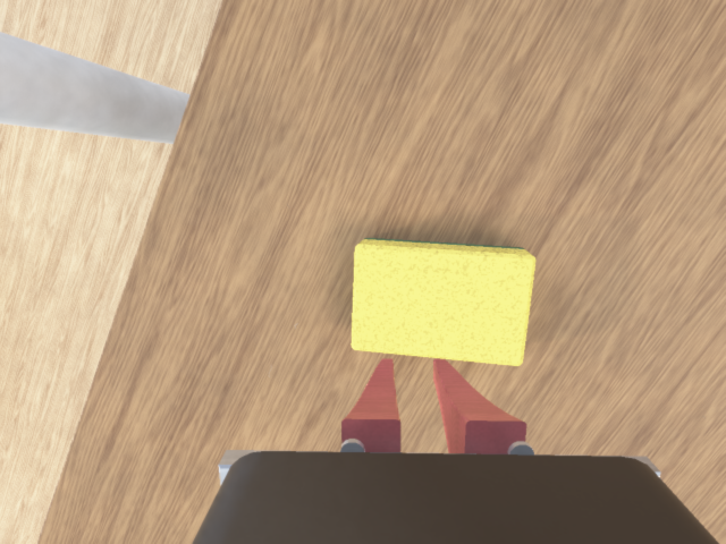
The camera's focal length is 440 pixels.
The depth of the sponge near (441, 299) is 24.8 cm.
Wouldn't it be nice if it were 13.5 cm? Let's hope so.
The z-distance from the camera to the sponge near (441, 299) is 24.8 cm.
